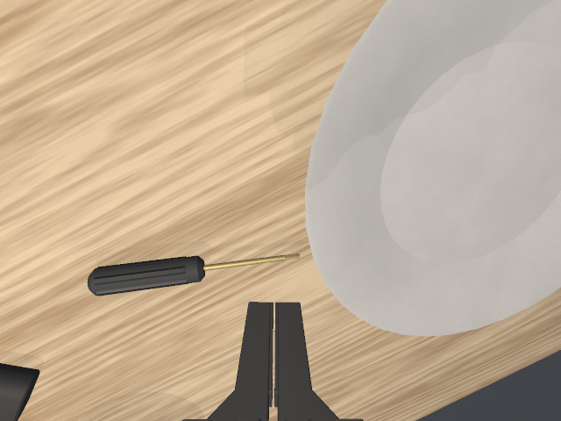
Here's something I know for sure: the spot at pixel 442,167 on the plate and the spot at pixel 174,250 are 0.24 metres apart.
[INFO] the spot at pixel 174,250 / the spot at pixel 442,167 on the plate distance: 0.24 metres
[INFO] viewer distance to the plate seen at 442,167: 0.25 metres
